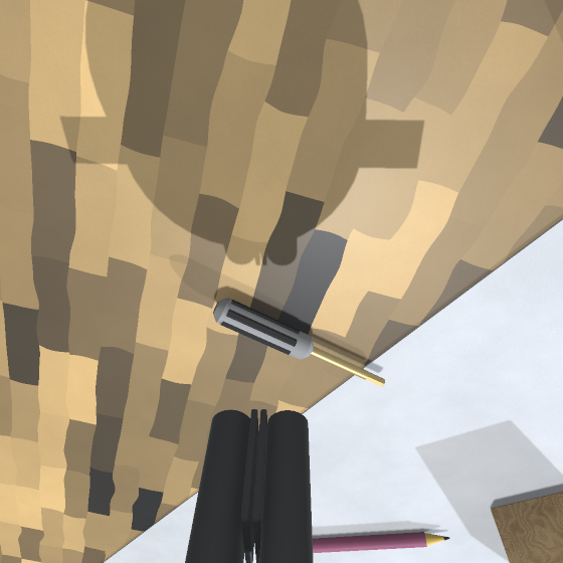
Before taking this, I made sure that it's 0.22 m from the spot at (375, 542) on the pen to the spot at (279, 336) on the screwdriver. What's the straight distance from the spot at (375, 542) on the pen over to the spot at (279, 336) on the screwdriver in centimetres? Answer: 22 cm
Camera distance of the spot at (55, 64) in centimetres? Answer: 17.1 cm
